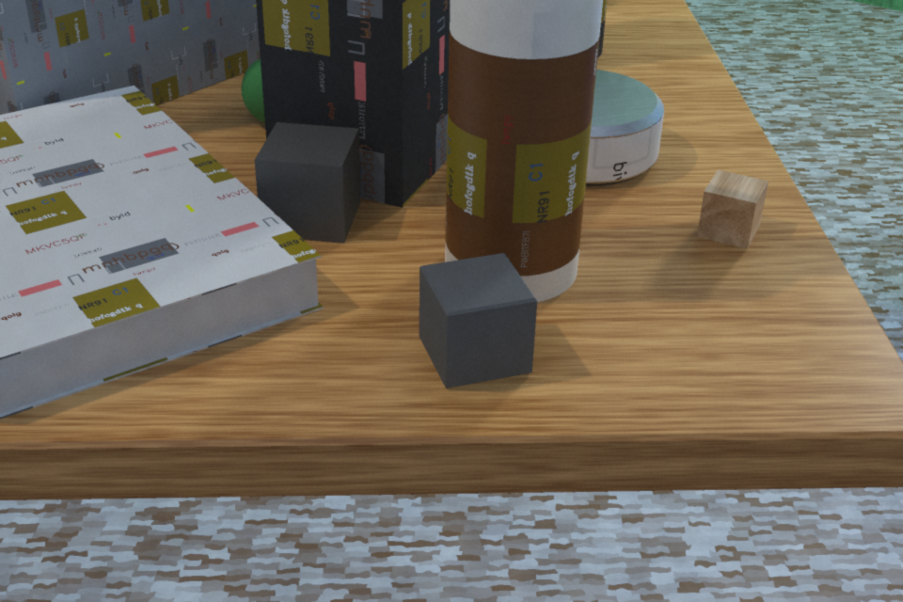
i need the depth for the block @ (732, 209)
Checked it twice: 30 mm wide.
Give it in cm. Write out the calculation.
True size: about 3.0 cm (as stated)
Edge pixels: (703, 202), (761, 215)
Apparent size = sqrt((761 - 703)^2 + (215 - 202)^2) = 59 px
Focal length: about 1170 px
Depth = focal length * true size / apparent size = 1170 * 3.0 / 59 = 59.5 cm
